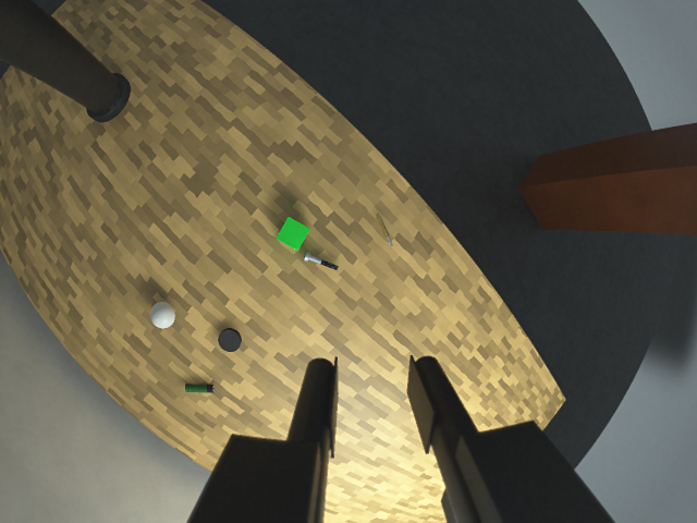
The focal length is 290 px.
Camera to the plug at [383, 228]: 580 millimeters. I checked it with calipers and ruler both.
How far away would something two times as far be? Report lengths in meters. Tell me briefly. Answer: That comes to 1.16m.
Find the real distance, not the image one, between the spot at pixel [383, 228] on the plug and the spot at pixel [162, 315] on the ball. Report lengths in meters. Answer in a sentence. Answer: A string stretched from the spot at pixel [383, 228] on the plug to the spot at pixel [162, 315] on the ball would measure 0.473m.
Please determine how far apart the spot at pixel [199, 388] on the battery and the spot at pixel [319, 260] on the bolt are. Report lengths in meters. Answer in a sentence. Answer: As the crow flies, the spot at pixel [199, 388] on the battery to the spot at pixel [319, 260] on the bolt is 0.38m.
